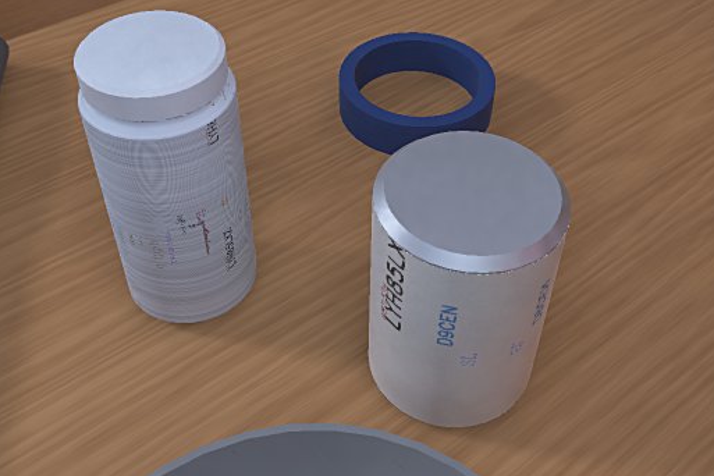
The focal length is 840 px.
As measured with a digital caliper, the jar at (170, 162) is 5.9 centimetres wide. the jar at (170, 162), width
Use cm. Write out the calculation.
Real size ≈ 5.9 cm (as stated)
No estimate is needed, so the answer is 5.9 cm.
